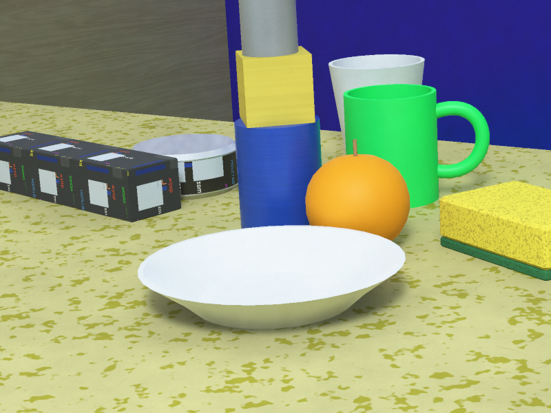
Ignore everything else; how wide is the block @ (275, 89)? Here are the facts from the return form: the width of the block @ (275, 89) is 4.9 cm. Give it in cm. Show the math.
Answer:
Real size = 4.9 cm (your figure)
There's nothing to calculate: the width is 4.9 cm.
